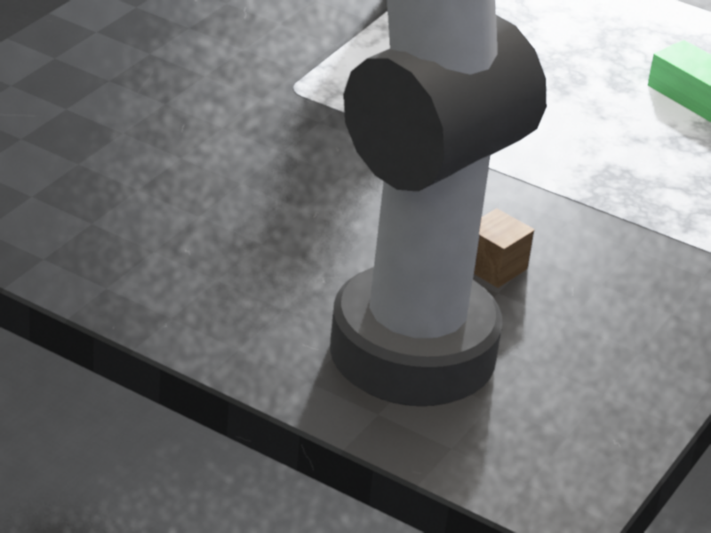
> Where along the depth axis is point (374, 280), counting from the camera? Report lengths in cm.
About 108.9 centimetres
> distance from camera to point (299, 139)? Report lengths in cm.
About 129.9 centimetres
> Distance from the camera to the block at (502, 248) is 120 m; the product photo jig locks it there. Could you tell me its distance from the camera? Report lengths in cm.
That 120 m doesn't fit this picture. I'd estimate 117.1 centimetres.
